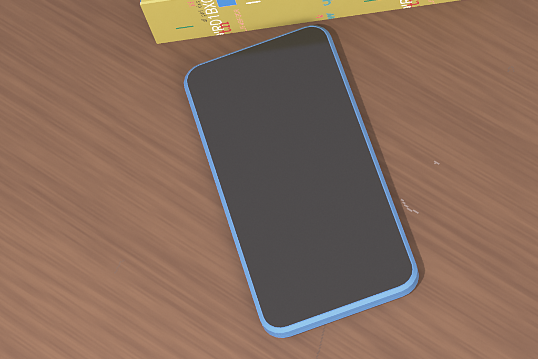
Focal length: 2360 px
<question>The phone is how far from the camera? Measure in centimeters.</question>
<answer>About 110.3cm.</answer>
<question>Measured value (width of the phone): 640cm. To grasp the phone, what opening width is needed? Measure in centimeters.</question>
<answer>Roughly 7.5cm. The 640cm figure must have the wrong number or unit.</answer>
